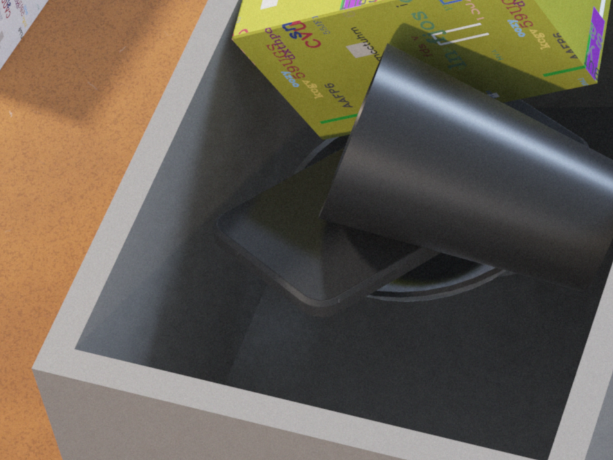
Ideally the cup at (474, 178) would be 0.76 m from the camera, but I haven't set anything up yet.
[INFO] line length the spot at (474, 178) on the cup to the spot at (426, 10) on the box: 0.072 m.
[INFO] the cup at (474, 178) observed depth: 0.896 m.
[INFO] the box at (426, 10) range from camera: 0.925 m.
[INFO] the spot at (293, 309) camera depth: 1.083 m.
